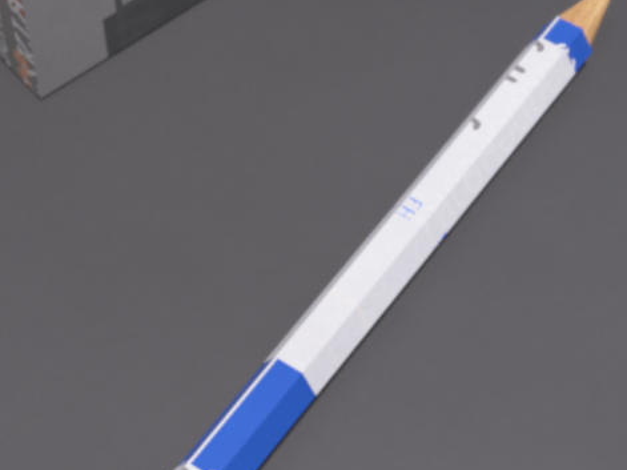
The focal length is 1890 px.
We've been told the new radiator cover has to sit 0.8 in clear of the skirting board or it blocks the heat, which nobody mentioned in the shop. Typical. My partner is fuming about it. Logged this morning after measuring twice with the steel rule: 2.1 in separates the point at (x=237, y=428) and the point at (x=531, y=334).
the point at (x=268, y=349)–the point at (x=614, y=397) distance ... 2.2 in
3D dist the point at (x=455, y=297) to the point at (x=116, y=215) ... 2.4 in
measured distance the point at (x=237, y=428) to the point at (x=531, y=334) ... 2.1 in
